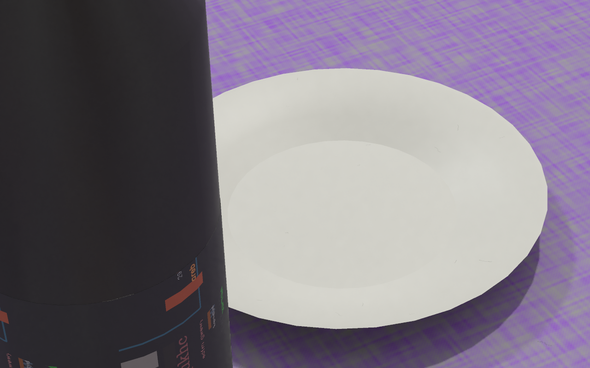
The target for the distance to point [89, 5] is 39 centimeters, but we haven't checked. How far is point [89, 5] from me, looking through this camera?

Roughly 38.2 centimeters from the viewpoint.

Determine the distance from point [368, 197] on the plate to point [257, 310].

10.9 centimeters

